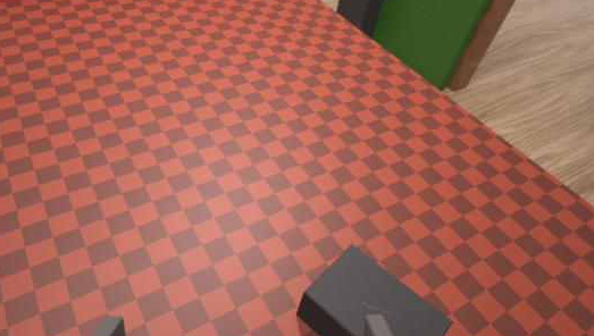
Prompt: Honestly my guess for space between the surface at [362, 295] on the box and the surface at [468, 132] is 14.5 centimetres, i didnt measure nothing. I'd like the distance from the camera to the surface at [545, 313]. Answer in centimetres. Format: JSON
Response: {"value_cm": 24.2}

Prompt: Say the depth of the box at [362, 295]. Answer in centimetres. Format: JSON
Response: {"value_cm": 19.8}

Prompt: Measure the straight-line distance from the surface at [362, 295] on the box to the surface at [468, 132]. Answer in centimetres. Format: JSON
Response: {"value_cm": 22.6}

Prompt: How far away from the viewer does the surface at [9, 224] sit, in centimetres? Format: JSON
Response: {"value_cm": 23}

